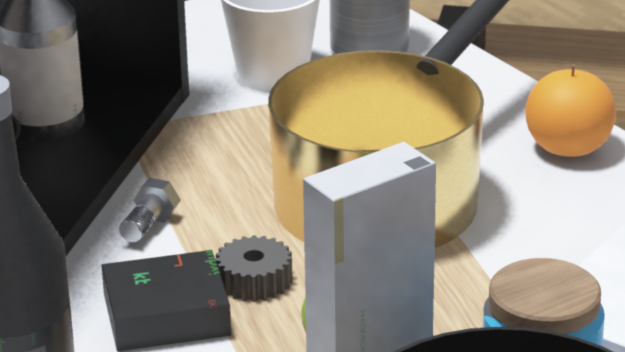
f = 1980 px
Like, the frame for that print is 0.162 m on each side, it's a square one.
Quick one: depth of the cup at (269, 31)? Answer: Around 1.728 m.
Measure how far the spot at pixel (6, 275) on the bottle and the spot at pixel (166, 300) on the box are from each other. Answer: I get 0.279 m.
